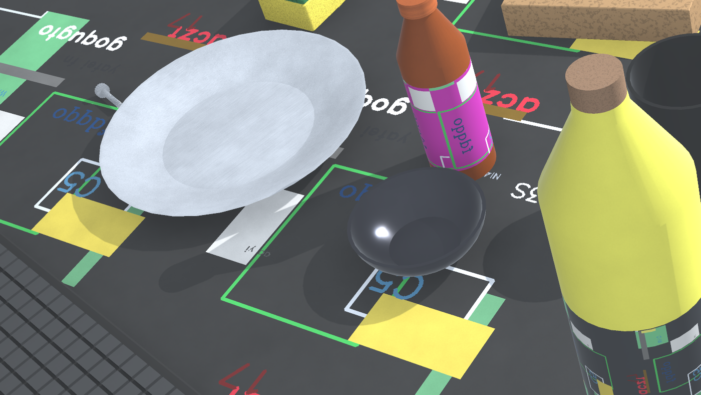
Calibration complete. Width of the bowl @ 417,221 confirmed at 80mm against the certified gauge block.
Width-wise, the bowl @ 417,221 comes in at 80mm.
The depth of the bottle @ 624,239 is 536mm.
